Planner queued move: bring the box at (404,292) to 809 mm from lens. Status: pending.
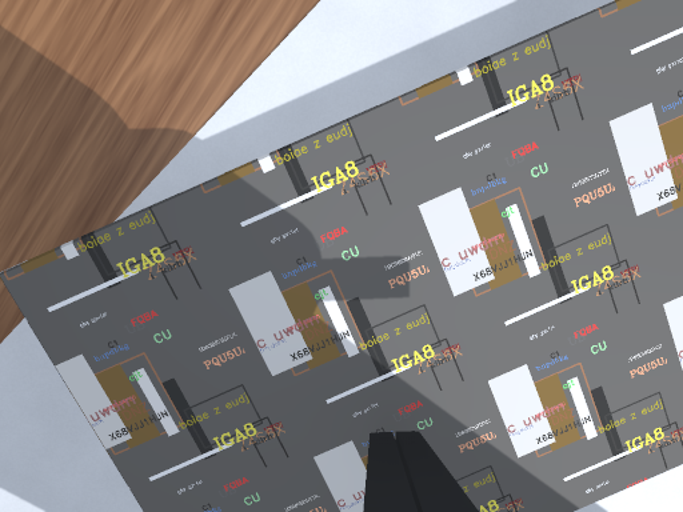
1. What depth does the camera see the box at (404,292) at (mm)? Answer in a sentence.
The box at (404,292) sits 128 mm from the camera.
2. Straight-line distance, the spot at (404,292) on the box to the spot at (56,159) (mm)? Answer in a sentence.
Measured in 3D, the distance from the spot at (404,292) on the box to the spot at (56,159) is 119 mm.
